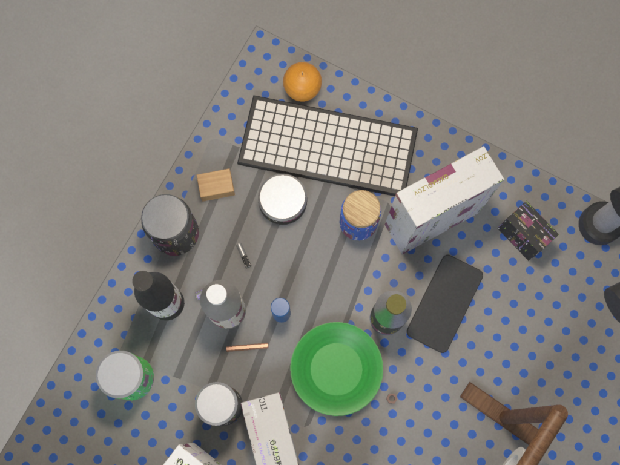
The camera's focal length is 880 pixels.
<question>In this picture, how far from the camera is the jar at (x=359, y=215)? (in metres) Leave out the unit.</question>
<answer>1.44</answer>
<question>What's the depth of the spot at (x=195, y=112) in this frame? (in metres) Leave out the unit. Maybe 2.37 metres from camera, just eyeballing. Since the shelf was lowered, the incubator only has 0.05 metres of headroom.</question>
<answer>2.59</answer>
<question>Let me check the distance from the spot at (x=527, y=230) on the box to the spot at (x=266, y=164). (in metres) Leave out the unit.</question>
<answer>0.46</answer>
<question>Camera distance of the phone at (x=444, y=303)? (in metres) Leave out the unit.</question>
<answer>1.51</answer>
